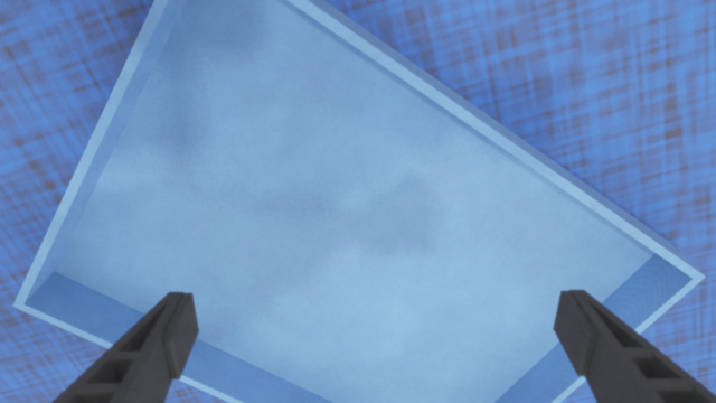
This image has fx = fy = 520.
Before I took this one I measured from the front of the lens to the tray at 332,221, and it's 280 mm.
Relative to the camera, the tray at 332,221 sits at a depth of 280 mm.
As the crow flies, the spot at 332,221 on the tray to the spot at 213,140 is 75 mm.
